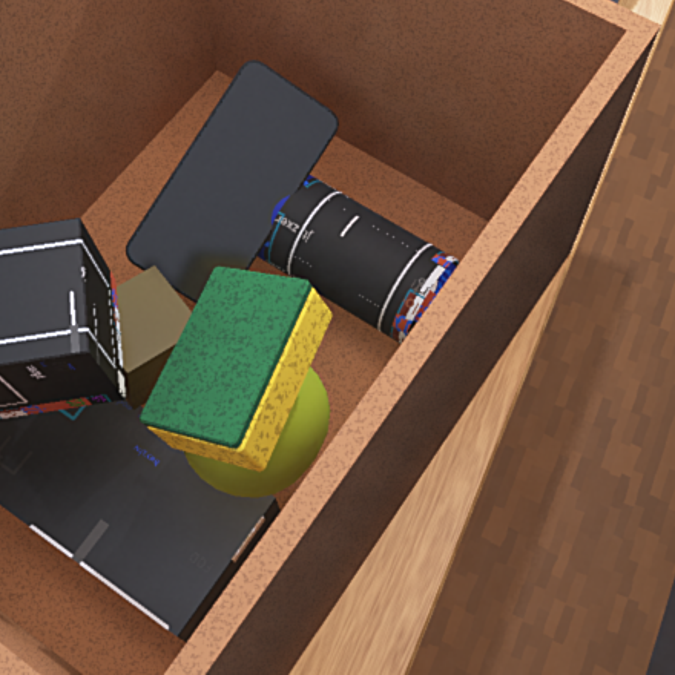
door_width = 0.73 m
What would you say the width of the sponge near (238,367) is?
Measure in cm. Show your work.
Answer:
Depth ≈ 49.5 cm
Edges: (179, 337), (298, 389)
Apparent size = √((298 - 179)² + (389 - 337)²) = 130 px
Focal length ≈ 1030 px
Actual size = depth × apparent size / focal length = 49.5 × 130 / 1030 = 6.2 cm
